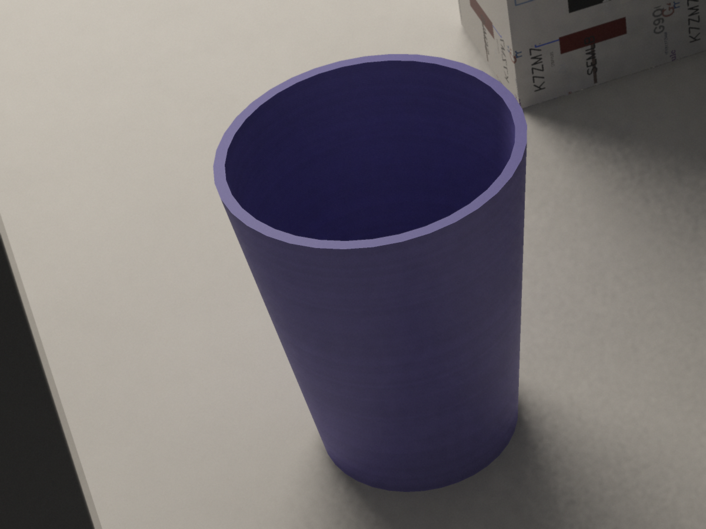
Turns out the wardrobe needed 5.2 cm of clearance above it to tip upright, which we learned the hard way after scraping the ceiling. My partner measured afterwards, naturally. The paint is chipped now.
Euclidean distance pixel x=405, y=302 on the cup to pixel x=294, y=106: 7.3 cm
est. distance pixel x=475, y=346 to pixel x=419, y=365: 1.6 cm
